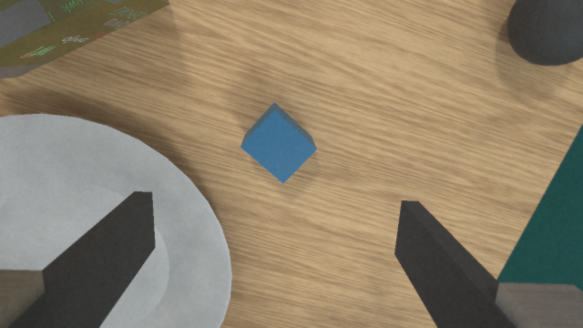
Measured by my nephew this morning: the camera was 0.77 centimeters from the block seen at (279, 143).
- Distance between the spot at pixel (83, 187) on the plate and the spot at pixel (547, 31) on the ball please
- The distance is about 32.1 centimeters.
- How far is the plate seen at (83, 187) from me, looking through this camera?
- It's roughly 27.1 centimeters from the lens.
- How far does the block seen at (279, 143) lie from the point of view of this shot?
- 0.77 centimeters can't be right. It looks like about 23.3 centimeters.
